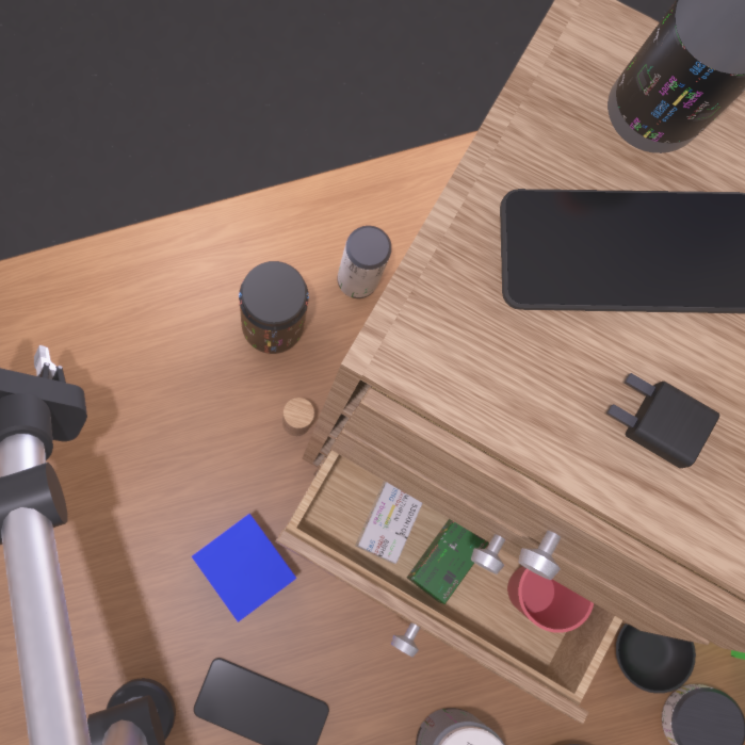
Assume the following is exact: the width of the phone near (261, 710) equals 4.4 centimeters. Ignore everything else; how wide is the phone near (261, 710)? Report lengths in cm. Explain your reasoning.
Actual span ≈ 4.4 cm (your figure)
Answer: 4.4 cm
